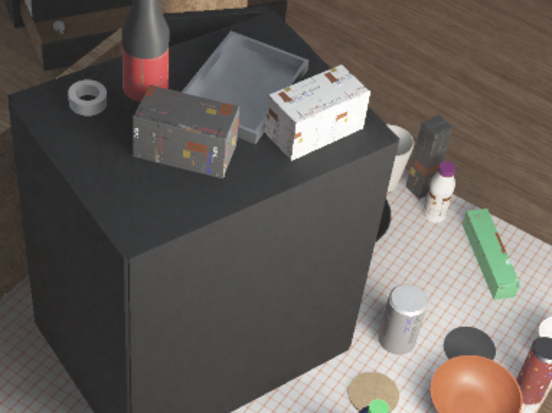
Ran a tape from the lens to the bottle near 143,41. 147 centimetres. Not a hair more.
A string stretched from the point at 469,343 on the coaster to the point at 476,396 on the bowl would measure 11 centimetres.
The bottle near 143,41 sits 147 centimetres from the camera.
